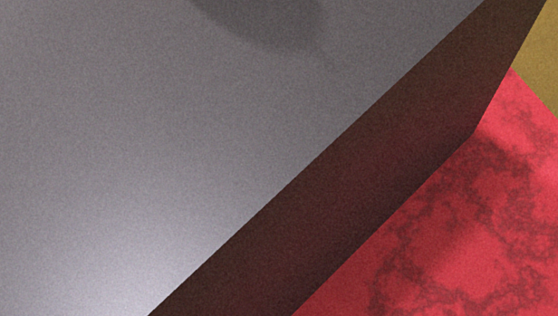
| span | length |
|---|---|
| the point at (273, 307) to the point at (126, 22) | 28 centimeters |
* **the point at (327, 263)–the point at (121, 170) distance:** 32 centimeters
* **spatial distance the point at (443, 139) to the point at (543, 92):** 94 centimeters
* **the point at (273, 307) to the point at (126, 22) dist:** 28 centimeters
